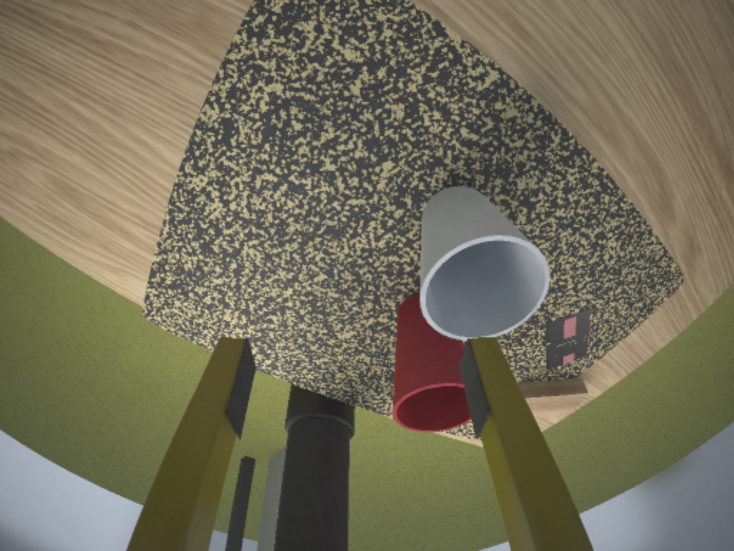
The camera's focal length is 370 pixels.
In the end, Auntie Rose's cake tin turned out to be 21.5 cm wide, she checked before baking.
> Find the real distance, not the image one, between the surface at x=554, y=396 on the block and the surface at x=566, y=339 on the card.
It's about 8.3 cm.
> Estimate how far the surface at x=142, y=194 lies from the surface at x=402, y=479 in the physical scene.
roughly 228.7 cm
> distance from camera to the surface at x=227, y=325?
34.6 cm from the camera.
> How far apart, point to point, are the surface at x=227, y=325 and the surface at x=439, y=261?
It's about 24.1 cm.
